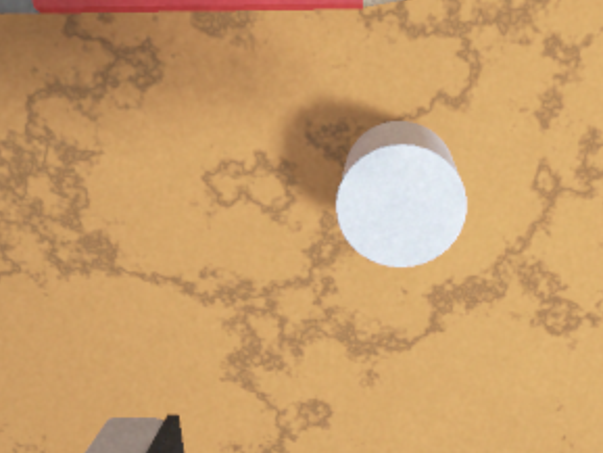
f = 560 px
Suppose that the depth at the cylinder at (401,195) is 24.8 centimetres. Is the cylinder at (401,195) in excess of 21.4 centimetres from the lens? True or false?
true
